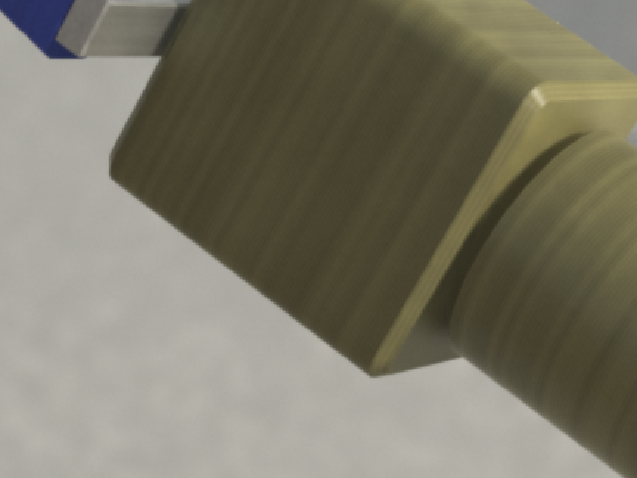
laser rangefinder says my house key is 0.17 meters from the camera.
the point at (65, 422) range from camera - 0.781 meters
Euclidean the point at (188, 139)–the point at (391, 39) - 0.04 meters
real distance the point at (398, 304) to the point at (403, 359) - 0.011 meters
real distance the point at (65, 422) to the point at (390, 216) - 0.395 meters
